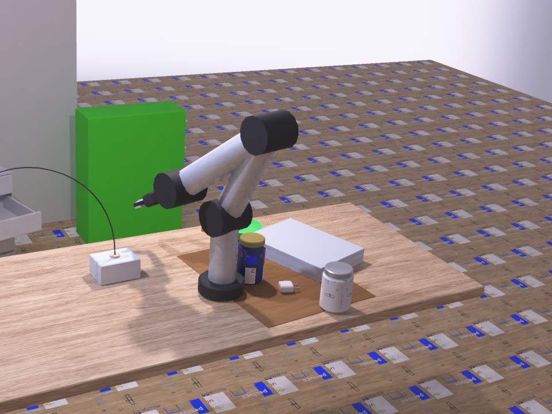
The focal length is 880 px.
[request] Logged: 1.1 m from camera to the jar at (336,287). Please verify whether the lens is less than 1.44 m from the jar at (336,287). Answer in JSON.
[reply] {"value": true}
